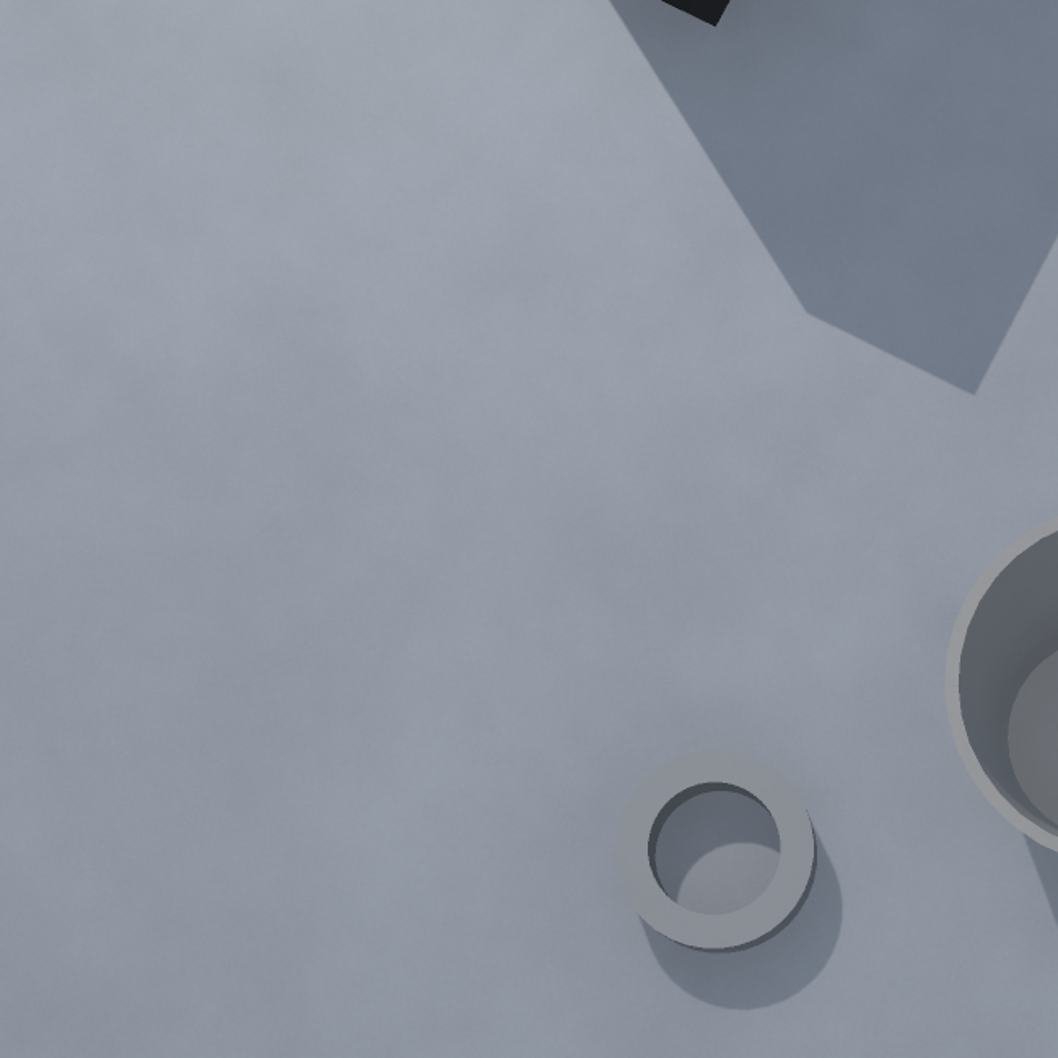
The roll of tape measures 1.9 inches across.
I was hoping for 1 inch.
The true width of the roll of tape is 1.9 inches.
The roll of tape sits 30 inches from the camera.
